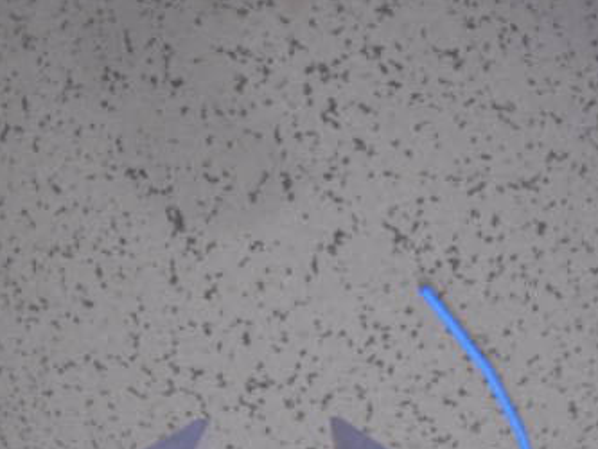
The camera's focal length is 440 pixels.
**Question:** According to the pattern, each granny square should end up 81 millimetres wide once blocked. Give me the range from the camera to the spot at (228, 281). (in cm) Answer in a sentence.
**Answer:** The spot at (228, 281) is at a depth of 22.2 centimeters.

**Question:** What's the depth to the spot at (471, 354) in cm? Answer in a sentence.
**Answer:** The range from the camera to the spot at (471, 354) is 21.5 centimeters.

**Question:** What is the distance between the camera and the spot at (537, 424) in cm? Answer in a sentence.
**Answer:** Seen from the camera, the spot at (537, 424) lies at a depth of 22.3 centimeters.

